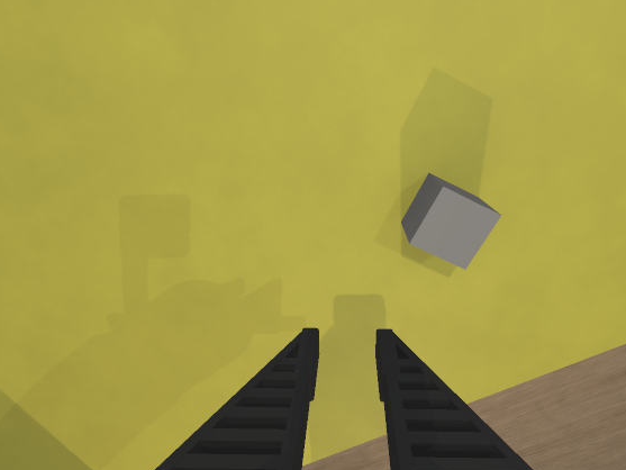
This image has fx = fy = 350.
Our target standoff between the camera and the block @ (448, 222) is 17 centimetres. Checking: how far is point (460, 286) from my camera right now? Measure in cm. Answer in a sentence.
The range from the camera to point (460, 286) is 23.3 centimetres.
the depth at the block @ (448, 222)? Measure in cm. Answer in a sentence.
The camera is separated from the block @ (448, 222) by 18 centimetres.
